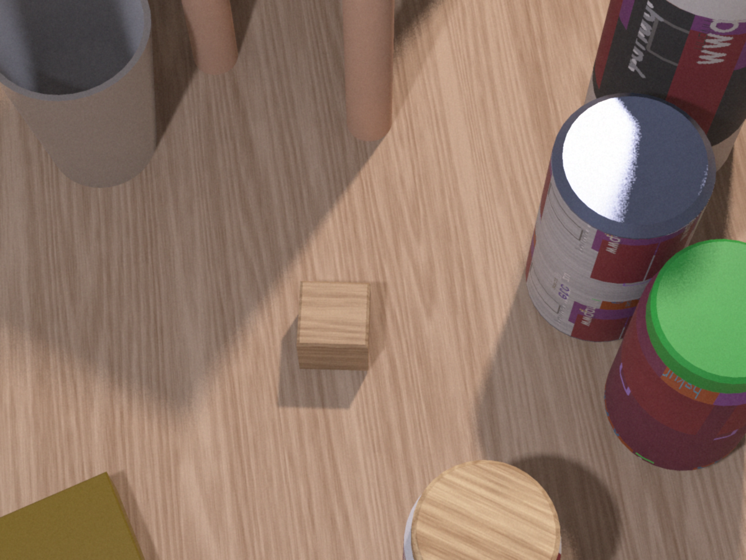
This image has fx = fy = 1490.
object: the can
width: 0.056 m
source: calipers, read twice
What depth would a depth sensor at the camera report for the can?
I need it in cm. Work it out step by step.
Actual size = 5.6 cm (from the question)
Edges: (545, 184), (683, 248)
Size in pixels = sqrt((683 - 545)**2 + (248 - 184)**2) = 152 px
Depth = focal length * actual size / size in pixels = 1490 * 5.6 / 152 = 54.9 cm
